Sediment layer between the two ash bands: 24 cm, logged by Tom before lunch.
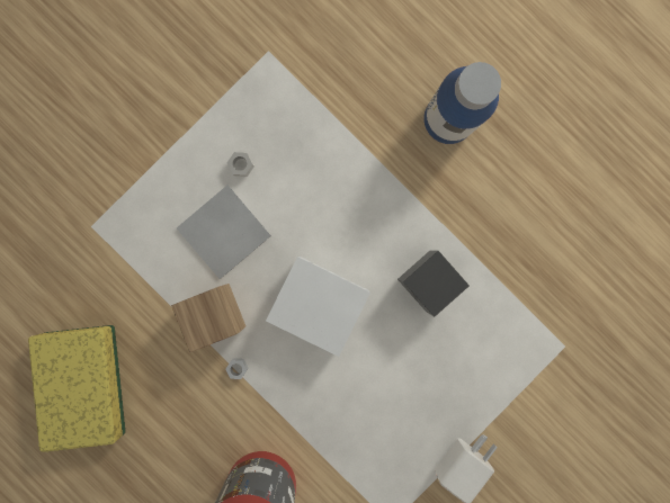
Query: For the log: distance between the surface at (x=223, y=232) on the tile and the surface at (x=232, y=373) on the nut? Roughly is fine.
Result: 12 cm.
